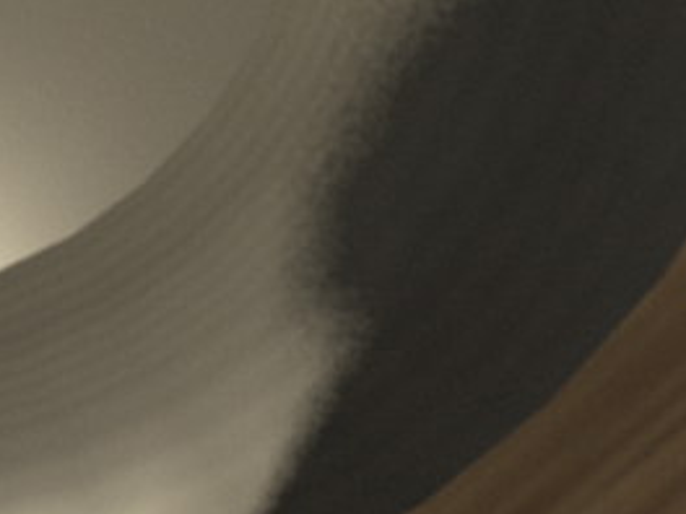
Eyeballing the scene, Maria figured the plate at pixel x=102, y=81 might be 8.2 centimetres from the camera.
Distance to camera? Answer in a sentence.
Relative to the camera, the plate at pixel x=102, y=81 sits at a depth of 8.9 centimetres.

